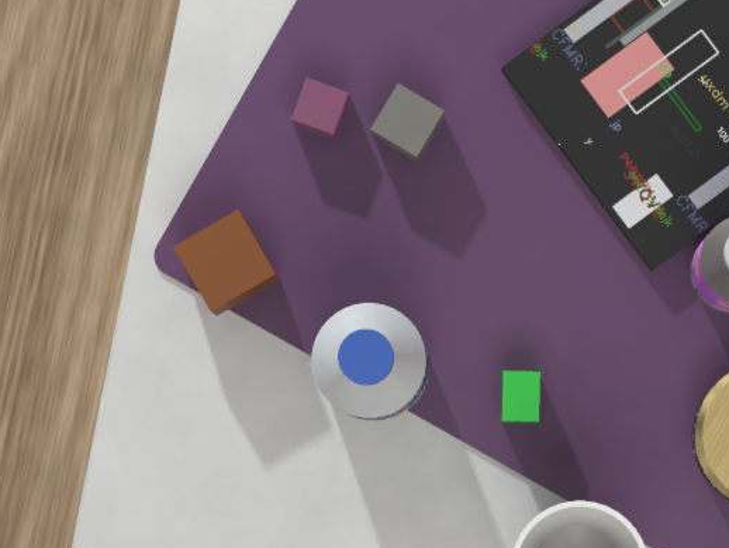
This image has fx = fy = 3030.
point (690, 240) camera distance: 1.75 m
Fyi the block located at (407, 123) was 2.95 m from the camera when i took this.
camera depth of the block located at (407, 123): 2.95 m
